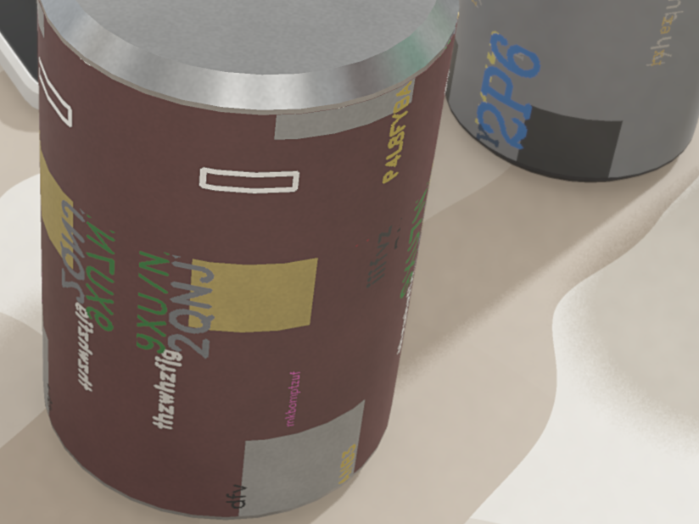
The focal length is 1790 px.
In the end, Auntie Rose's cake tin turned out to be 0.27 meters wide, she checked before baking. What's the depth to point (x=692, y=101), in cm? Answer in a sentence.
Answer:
Along the camera's viewing axis, point (x=692, y=101) is 44.3 cm out.
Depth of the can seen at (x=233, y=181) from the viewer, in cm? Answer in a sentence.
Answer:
The range from the camera to the can seen at (x=233, y=181) is 29.5 cm.
